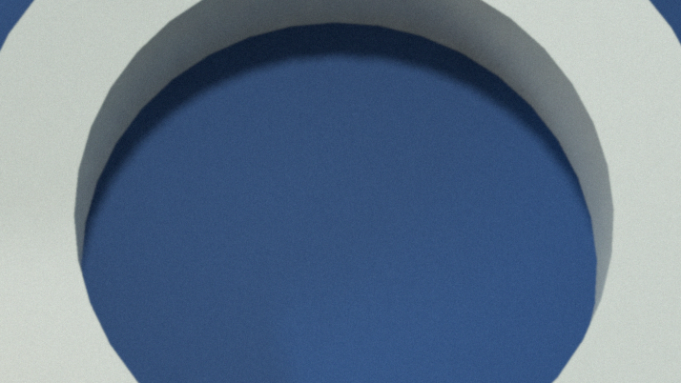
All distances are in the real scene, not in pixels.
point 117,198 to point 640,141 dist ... 8 cm.
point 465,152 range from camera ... 51 cm.
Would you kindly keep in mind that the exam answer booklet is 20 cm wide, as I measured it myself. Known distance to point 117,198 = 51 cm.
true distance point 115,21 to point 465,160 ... 6 cm.
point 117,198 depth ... 51 cm.
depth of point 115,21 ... 49 cm.
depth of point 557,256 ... 51 cm.
